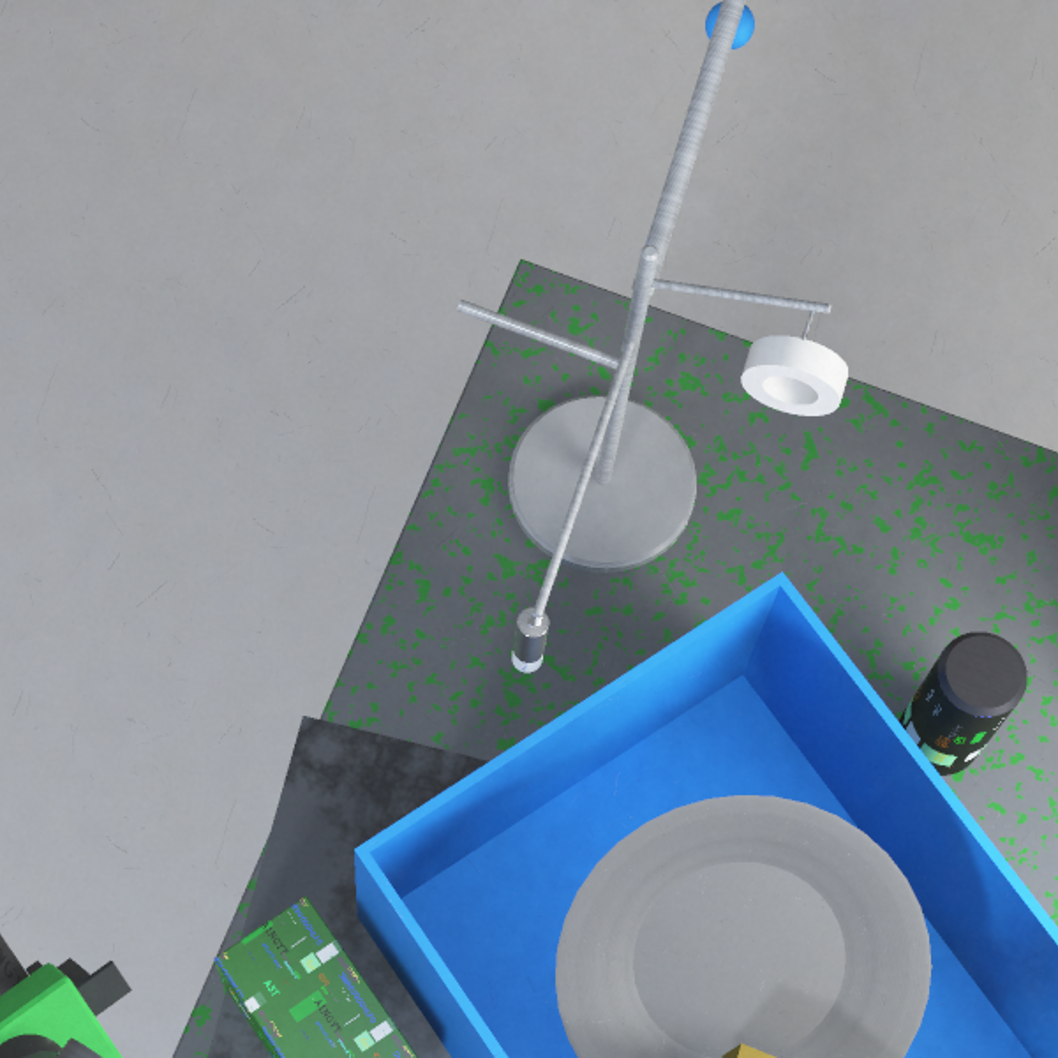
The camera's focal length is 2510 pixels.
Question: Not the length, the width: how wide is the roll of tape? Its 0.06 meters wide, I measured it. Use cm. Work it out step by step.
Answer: True span = 6.0 cm (your figure)
So the width is 6.0 cm.
